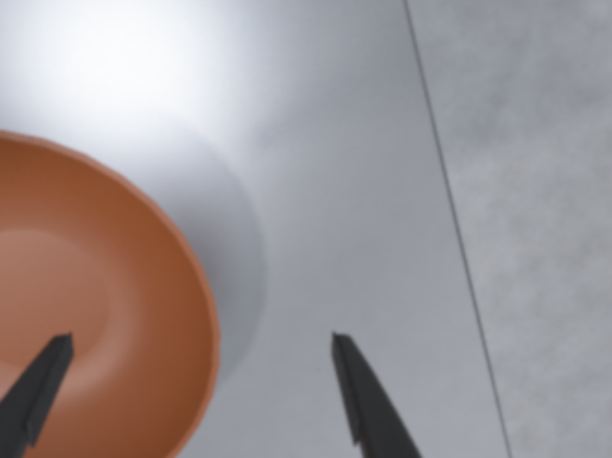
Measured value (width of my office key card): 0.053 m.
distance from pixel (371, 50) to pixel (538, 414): 1.332 m
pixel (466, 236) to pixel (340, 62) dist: 1.036 m
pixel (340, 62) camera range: 0.273 m
